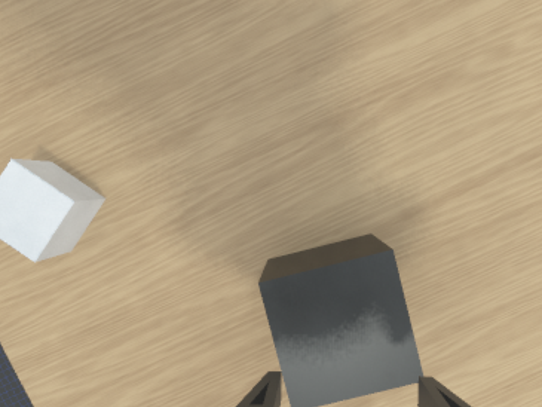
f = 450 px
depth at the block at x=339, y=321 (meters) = 0.183
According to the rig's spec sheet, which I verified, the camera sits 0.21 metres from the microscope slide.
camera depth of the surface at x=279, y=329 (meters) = 0.185
